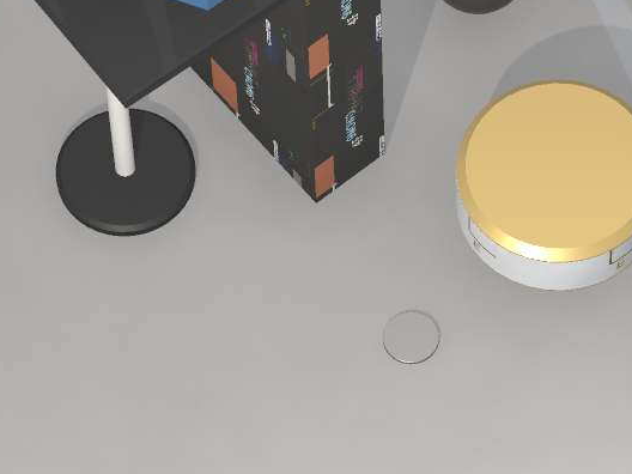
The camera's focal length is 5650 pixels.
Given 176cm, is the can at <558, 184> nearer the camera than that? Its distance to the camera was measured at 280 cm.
no

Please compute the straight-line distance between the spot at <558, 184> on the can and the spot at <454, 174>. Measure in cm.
Straight line: 7cm.

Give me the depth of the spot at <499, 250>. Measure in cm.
Depth: 280cm.

